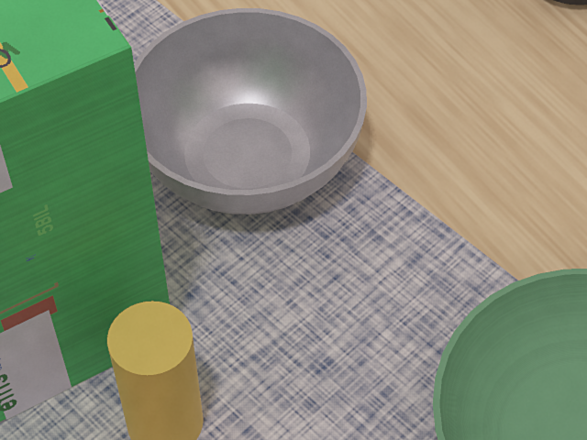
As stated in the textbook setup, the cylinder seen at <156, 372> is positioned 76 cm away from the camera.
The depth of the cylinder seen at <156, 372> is 76 cm.
